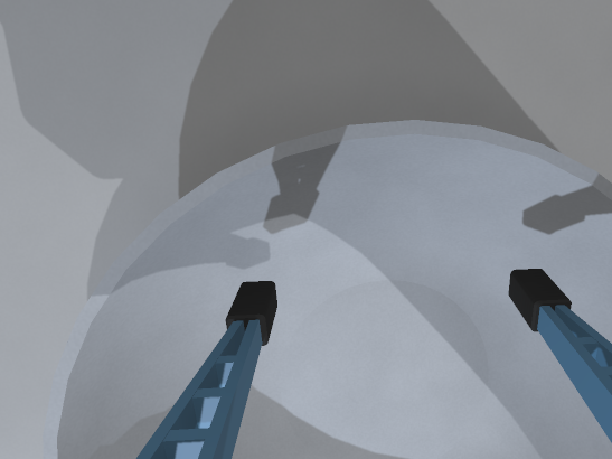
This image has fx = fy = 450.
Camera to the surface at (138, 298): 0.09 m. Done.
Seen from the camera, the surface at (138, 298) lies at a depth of 0.09 m.
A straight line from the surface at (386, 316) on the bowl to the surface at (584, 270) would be 0.05 m long.
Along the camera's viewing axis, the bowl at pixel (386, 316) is 0.12 m out.
